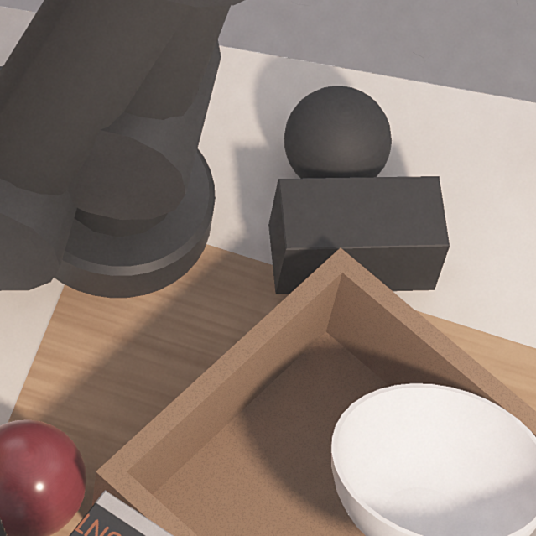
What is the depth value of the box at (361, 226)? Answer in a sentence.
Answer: The range from the camera to the box at (361, 226) is 1.36 m.
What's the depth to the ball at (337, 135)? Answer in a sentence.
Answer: The z-distance from the camera to the ball at (337, 135) is 1.39 m.
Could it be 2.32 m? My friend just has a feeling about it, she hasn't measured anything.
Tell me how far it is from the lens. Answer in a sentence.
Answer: The distance from the camera to the ball at (337, 135) is 1.39 m.
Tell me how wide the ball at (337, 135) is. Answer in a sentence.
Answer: The span of the ball at (337, 135) from edge to edge is 0.06 m.
